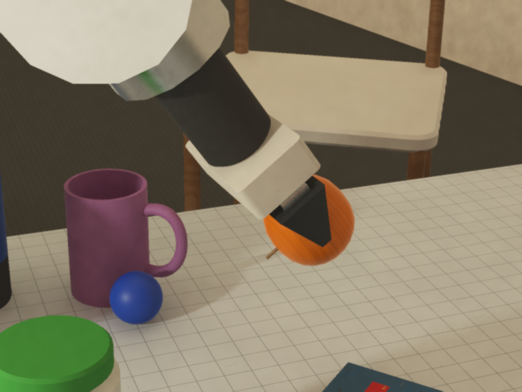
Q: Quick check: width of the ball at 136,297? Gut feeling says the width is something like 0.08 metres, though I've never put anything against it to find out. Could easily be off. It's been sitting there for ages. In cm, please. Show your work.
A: Depth ~ 82.2 cm
Endpoints: (109, 297), (162, 297)
Span in pixels = 162 - 109 = 53 px
Focal length ~ 1030 px
Actual span = depth * span in pixels / focal length = 82.2 * 53 / 1030 = 4.2 cm
